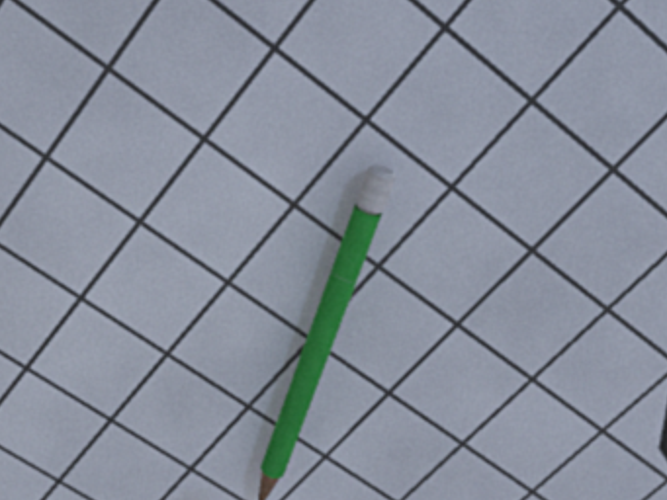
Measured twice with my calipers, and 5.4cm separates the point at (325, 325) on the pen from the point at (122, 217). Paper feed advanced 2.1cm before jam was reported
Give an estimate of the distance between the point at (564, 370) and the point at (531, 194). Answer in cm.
4.9 centimeters.
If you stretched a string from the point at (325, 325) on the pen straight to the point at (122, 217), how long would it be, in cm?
5.4 centimeters.
